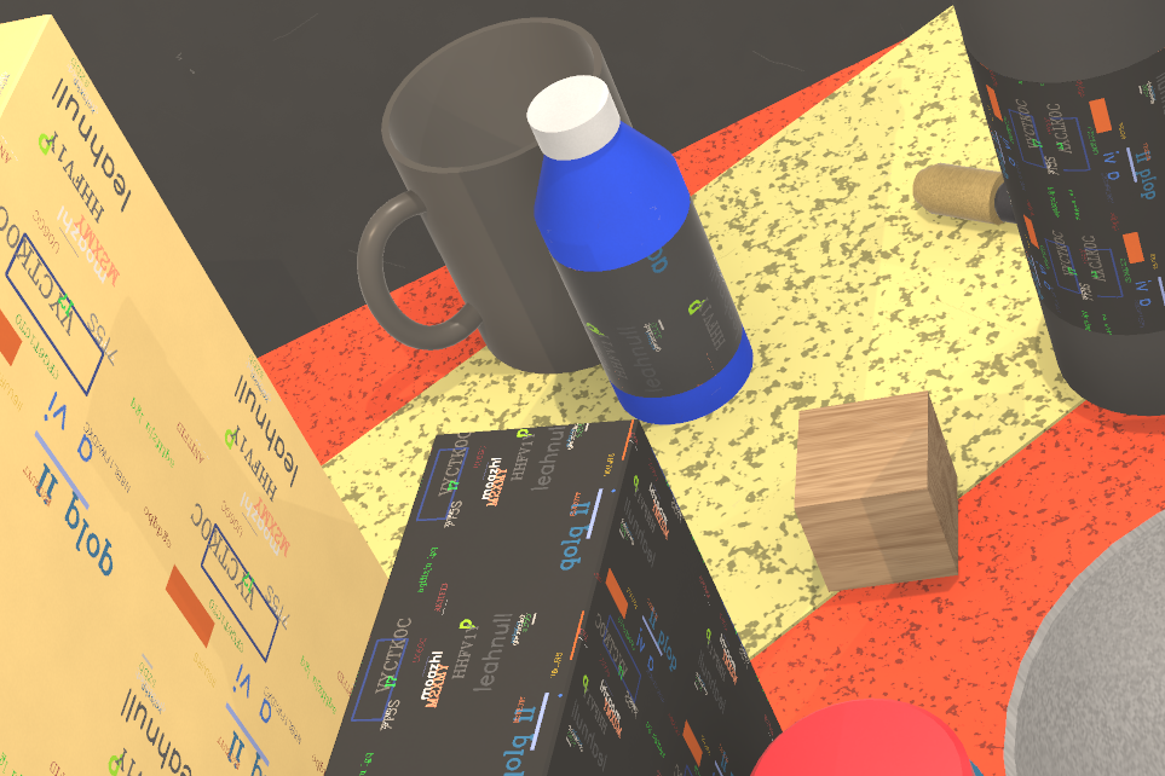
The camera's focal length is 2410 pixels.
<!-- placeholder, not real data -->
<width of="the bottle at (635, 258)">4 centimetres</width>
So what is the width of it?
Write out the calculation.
Depth ~ 86.7 cm
Edges: (561, 277), (700, 219)
Size in pixels = sqrt((700 - 561)**2 + (277 - 219)**2) = 151 px
Actual size = depth * size in pixels / focal length = 86.7 * 151 / 2410 = 5.4 cm
